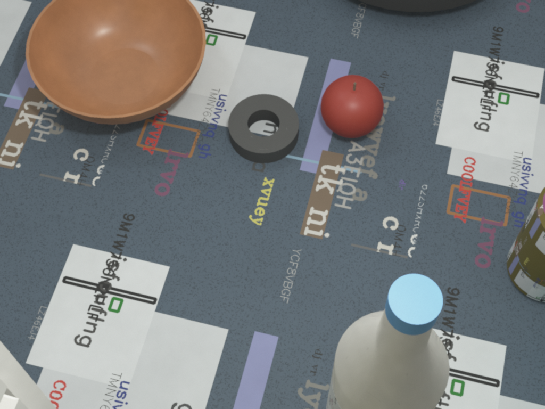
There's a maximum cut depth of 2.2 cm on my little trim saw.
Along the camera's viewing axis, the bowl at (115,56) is 93.6 cm out.
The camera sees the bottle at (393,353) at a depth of 52.6 cm.
